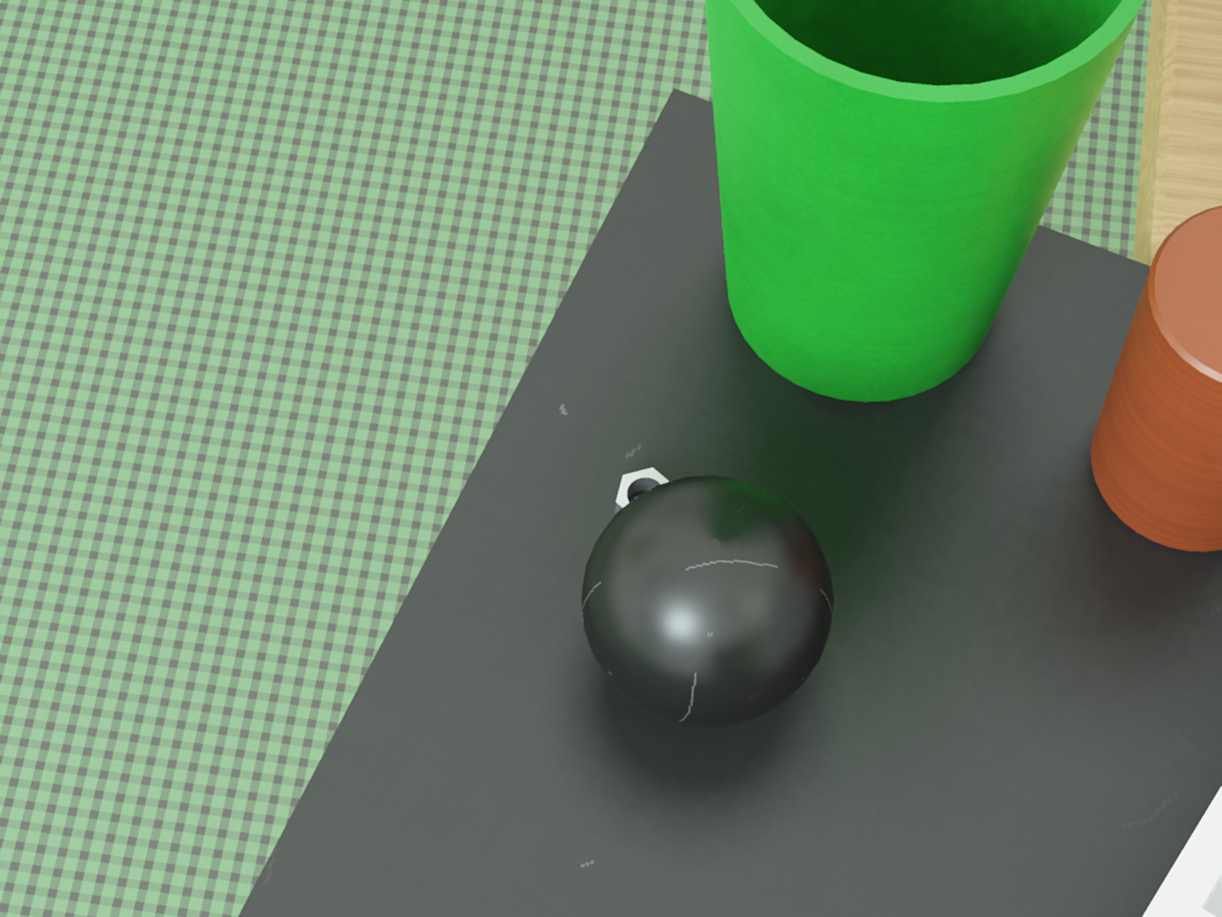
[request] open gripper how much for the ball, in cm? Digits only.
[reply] 4.2
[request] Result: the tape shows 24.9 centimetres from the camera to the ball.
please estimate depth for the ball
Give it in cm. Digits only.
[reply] 24.9
